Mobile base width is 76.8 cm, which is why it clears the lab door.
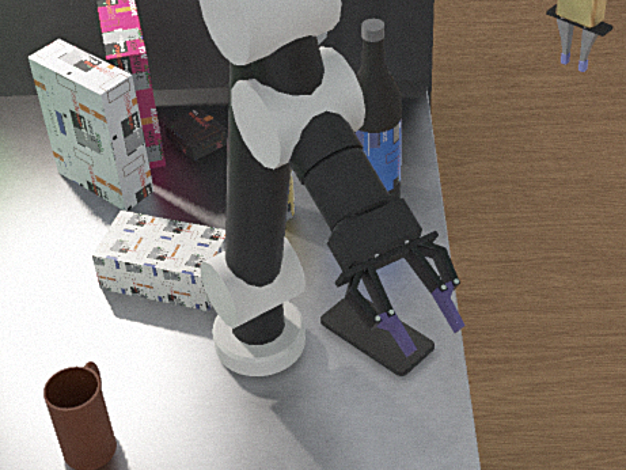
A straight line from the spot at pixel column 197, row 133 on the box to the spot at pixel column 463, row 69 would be 184.8 cm long.
